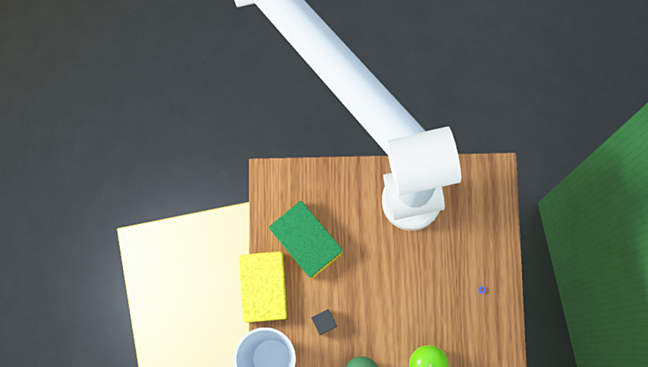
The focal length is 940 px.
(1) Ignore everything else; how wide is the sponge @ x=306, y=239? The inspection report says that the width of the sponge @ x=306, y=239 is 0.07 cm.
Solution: I think there's been a mix-up: it looks like 0.07 m, not 0.07 cm.
